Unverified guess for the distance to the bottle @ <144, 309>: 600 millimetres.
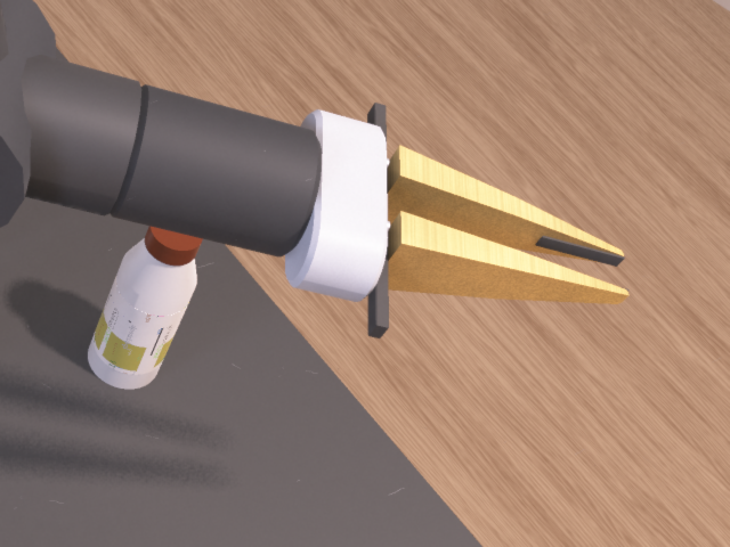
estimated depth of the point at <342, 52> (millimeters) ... 2306
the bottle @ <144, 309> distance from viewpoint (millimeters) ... 804
